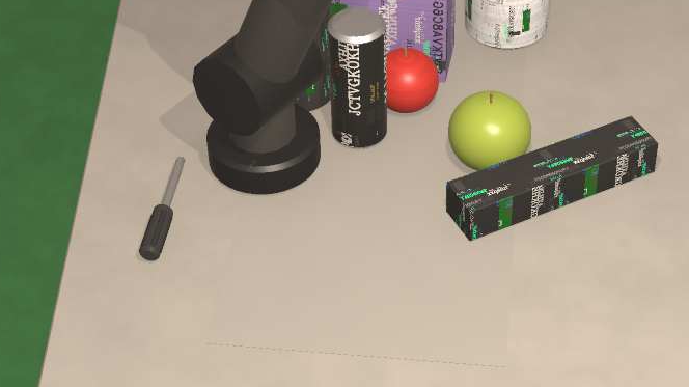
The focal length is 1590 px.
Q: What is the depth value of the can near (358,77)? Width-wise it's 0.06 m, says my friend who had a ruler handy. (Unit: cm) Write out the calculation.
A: Physical span = 6.0 cm (as stated)
Opposite edges: (330, 78), (386, 77)
Apparent span = sqrt((386 - 330)^2 + (78 - 77)^2) = 56 px
Depth = focal length * physical span / apparent span = 1590 * 6.0 / 56 = 170.4 cm
